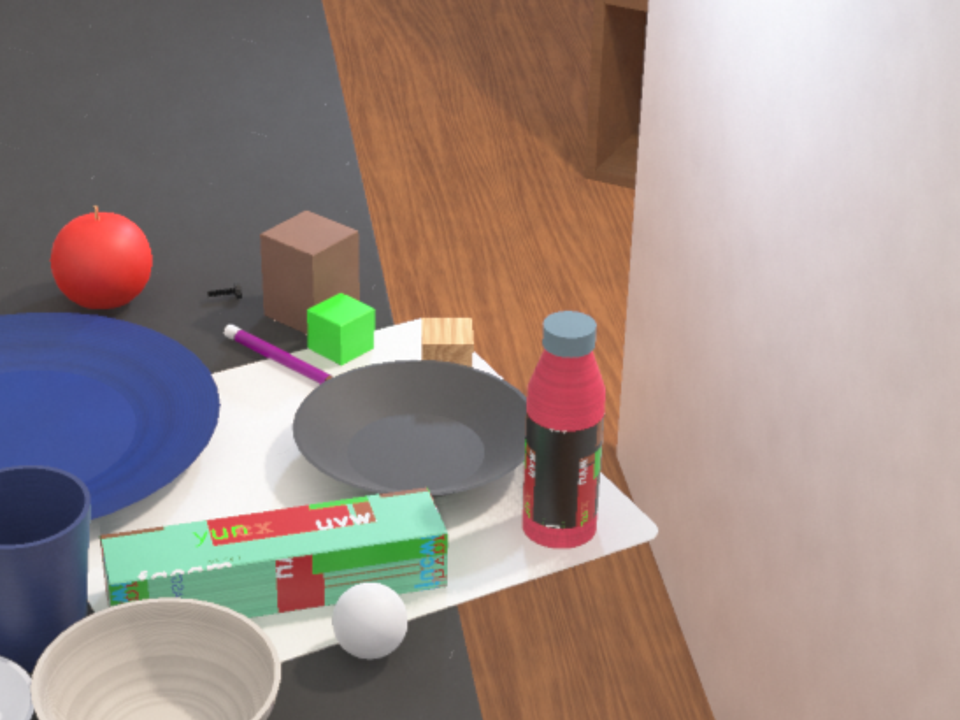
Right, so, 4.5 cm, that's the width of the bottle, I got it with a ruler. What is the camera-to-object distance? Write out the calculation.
True span ≈ 4.5 cm (as stated)
Endpoints: (525, 428), (602, 431)
Span in the image = √((602 − 525)² + (431 − 428)²) = 77 px
Focal length ≈ 1900 px
Distance from the camera = focal length × true span / span in the image = 1900 × 4.5 / 77 = 111.0 cm
